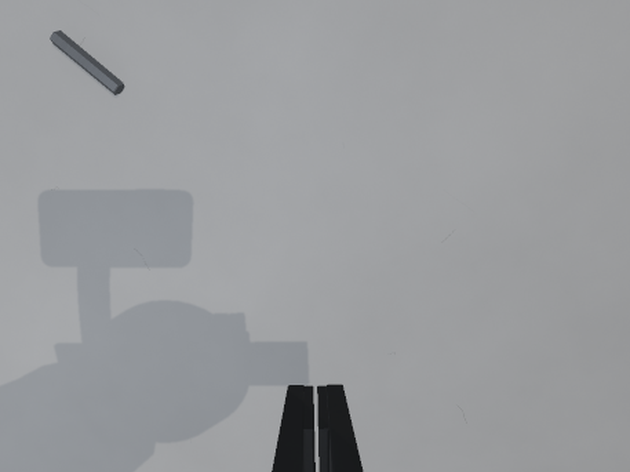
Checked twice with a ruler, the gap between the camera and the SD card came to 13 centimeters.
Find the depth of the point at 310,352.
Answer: about 20.7 centimeters
